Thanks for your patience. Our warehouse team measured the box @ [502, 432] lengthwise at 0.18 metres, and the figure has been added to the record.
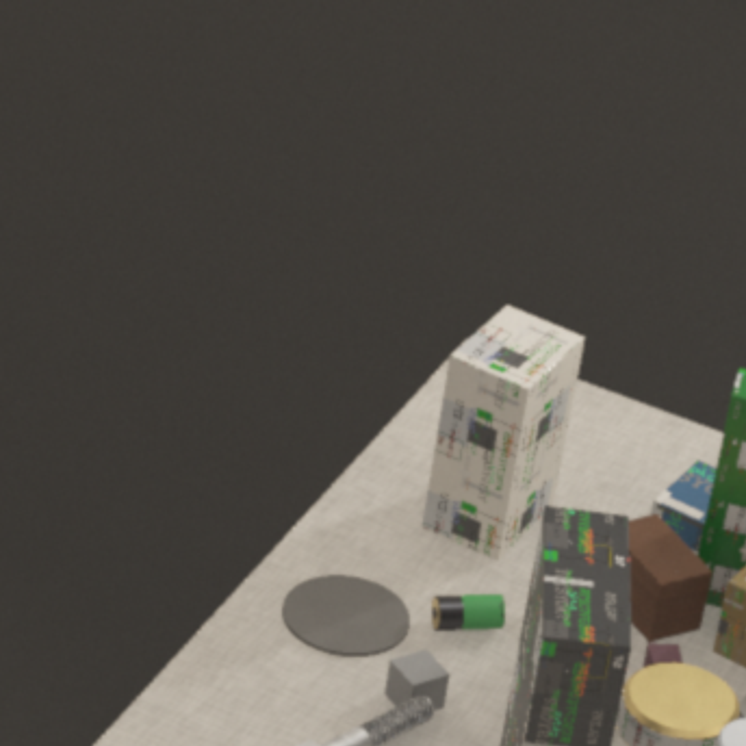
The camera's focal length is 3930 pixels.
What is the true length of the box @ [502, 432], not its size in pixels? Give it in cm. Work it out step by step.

Actual size = 18.0 cm, as given
No estimate is needed, so the answer is 18.0 cm.
